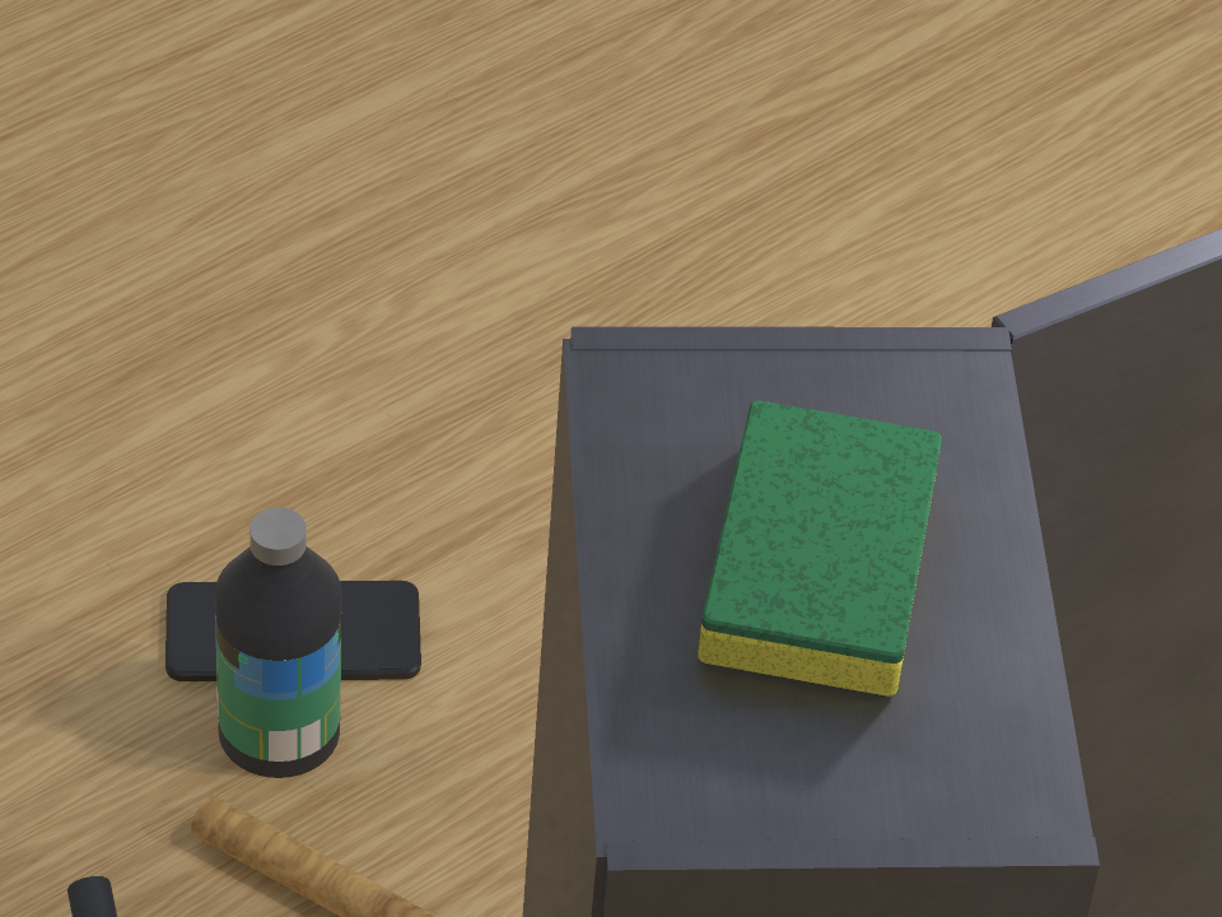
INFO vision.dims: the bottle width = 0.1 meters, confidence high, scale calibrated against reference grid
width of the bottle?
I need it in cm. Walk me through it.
True size: about 10.0 cm (as stated)
No estimate is needed, so the answer is 10.0 cm.
